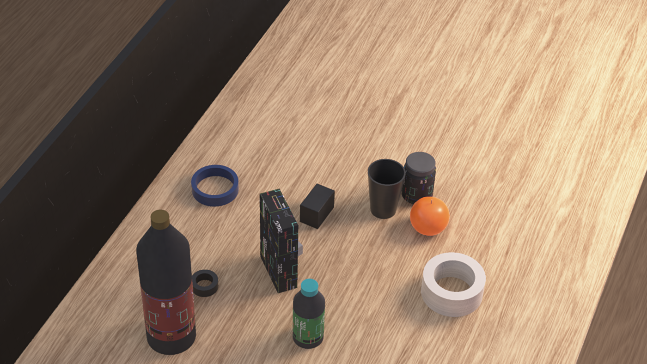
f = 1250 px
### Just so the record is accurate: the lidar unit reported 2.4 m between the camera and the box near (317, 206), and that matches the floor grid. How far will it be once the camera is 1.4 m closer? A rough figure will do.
That would be 1 m.

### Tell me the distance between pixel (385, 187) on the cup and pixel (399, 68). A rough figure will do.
Going straight from pixel (385, 187) on the cup to pixel (399, 68) covers 0.5 m.

